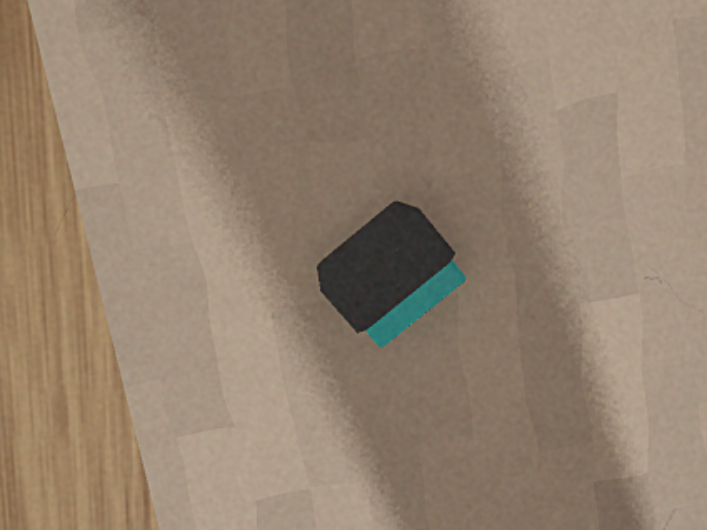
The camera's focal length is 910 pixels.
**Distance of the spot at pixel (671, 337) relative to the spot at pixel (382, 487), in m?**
0.105 m.

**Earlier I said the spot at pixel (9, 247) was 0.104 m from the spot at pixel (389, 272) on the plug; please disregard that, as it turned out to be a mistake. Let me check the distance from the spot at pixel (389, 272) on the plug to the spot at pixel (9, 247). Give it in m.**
0.112 m.

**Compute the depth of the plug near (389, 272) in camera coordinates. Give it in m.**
0.27 m.

